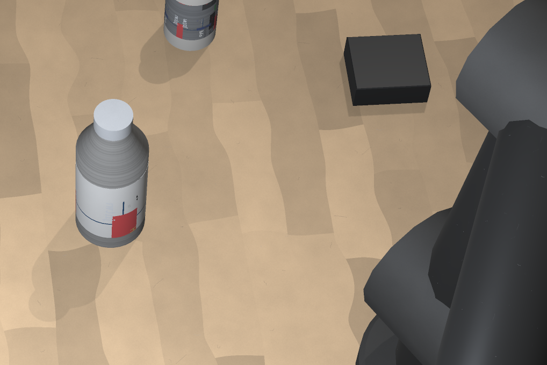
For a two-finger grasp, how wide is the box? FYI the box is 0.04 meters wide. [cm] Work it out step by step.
Real size = 4.0 cm (as stated)
No estimate is needed, so the answer is 4.0 cm.
